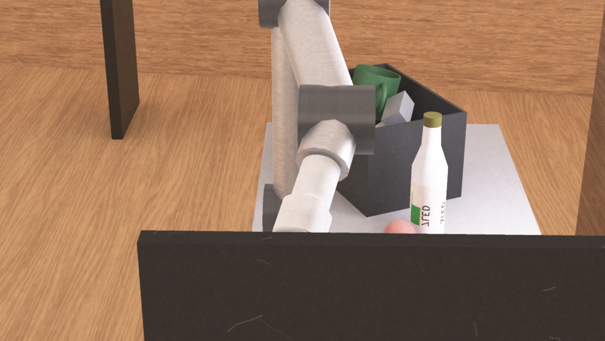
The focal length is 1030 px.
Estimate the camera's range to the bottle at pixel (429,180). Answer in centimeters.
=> 170.4 centimetres.
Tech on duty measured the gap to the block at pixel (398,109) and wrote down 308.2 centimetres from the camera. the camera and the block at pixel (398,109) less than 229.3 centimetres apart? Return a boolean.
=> False
